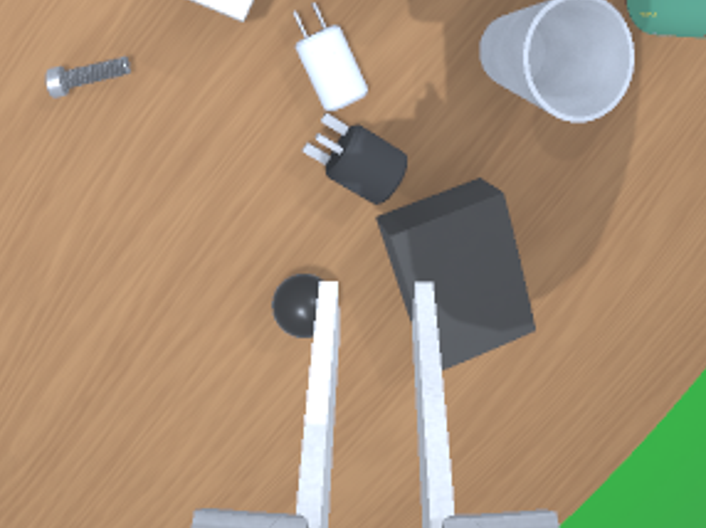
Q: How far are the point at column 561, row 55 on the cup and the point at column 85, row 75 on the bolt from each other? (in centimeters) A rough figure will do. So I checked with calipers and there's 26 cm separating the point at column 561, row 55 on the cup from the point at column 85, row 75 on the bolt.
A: 26 cm.
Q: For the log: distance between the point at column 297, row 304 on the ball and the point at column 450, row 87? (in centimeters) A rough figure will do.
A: 15 cm.
